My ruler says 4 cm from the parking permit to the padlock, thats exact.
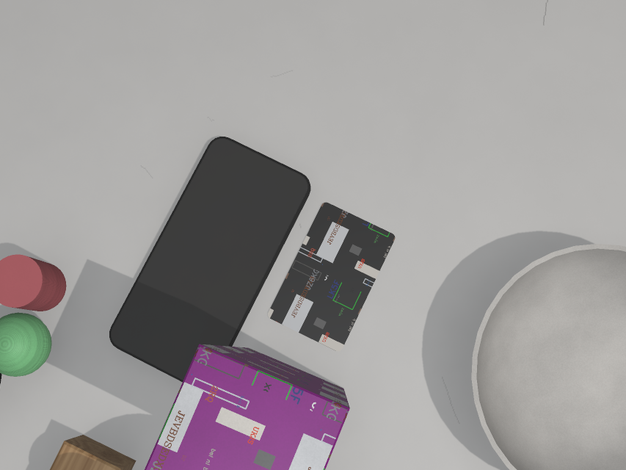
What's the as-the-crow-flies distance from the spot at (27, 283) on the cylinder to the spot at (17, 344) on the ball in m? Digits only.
0.037

